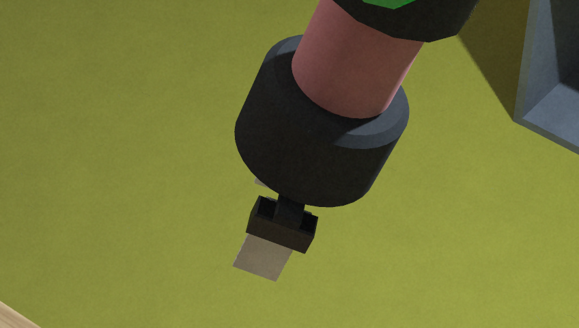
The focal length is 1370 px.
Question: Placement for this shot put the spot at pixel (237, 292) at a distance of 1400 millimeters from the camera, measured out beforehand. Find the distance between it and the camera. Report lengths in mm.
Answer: 1400

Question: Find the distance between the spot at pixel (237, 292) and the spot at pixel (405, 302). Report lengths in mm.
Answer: 171

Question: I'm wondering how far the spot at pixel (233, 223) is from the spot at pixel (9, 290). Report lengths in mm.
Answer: 245

